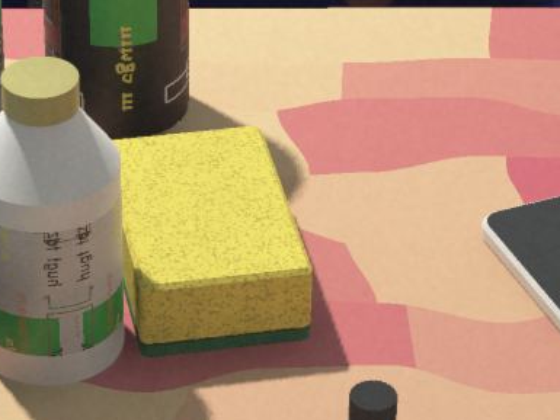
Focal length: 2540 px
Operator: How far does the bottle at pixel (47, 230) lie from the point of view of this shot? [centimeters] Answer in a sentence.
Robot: The camera is separated from the bottle at pixel (47, 230) by 98cm.
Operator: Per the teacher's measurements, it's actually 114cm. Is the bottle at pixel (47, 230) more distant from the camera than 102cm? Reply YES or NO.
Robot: YES
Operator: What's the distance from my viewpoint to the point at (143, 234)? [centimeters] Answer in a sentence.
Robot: The point at (143, 234) is at a depth of 122cm.
